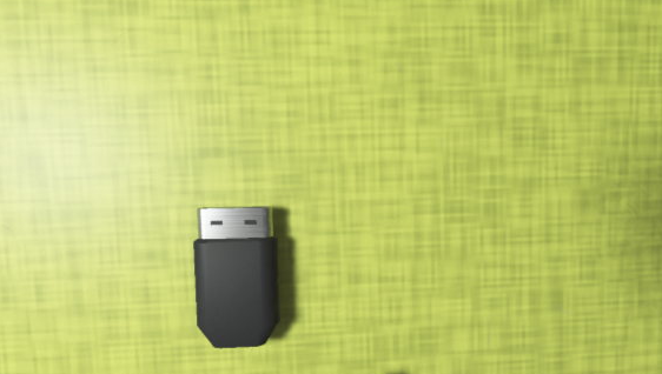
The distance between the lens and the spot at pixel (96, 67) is 11.9 centimetres.
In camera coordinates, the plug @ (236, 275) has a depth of 11.2 centimetres.
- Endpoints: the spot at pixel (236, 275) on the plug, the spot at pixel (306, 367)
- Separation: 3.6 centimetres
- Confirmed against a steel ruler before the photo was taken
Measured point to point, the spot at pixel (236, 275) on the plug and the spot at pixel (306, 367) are 3.6 centimetres apart.
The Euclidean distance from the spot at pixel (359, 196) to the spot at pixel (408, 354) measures 4.9 centimetres.
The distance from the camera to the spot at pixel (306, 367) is 12.2 centimetres.
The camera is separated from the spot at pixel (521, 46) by 12.3 centimetres.
